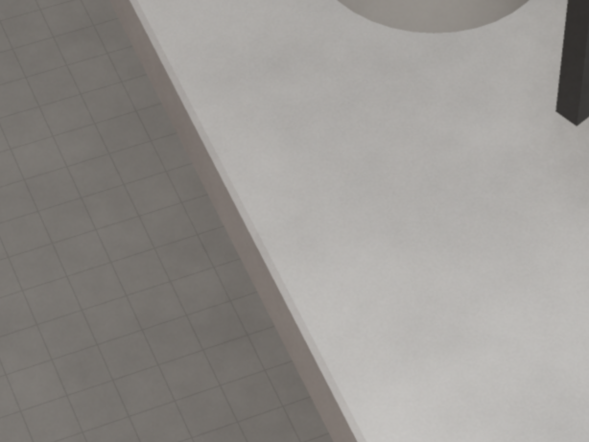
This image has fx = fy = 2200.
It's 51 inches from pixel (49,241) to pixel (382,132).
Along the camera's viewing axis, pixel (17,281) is 88.3 inches out.
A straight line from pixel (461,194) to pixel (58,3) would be 61.6 inches long.
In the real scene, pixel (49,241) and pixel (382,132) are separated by 51 inches, point to point.
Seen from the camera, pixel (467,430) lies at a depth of 35.7 inches.
